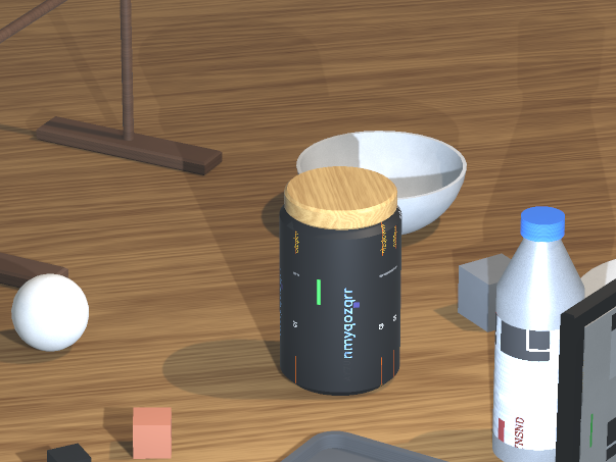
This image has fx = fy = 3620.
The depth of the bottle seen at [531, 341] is 8.1 feet.
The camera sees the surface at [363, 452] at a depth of 8.3 feet.
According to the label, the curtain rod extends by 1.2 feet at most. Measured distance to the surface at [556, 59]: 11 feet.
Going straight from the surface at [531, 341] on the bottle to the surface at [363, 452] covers 0.5 feet.
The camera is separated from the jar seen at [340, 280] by 8.9 feet.
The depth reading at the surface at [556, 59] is 11 feet.
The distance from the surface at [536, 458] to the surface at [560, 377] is 2.7 feet.
